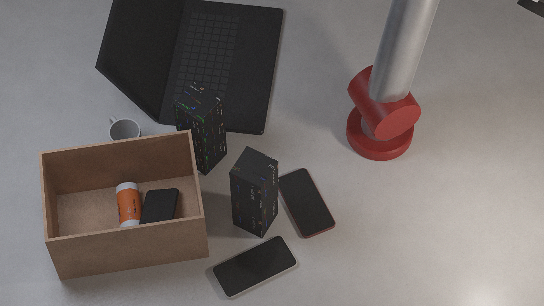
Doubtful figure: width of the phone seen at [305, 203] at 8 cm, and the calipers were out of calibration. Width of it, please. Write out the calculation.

Distance from the camera: about 226.2 cm
Endpoints: (289, 211), (320, 195)
Apparent size = sqrt((320 - 289)^2 + (211 - 195)^2) = 35 px
Focal length: about 1100 px
True size = distance from the camera * apparent size / focal length = 226.2 * 35 / 1100 = 7.2 cm
